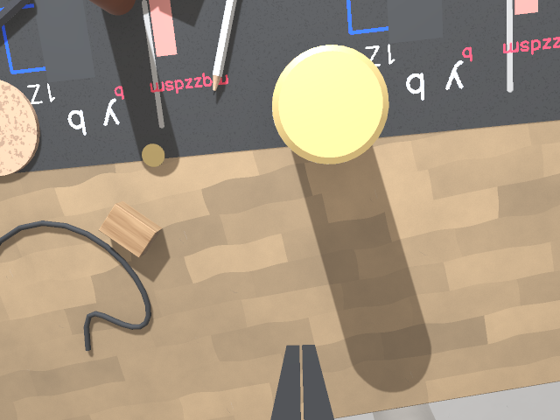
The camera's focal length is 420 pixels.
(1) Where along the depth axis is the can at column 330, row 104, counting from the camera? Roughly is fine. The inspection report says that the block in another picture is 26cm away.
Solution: 23cm
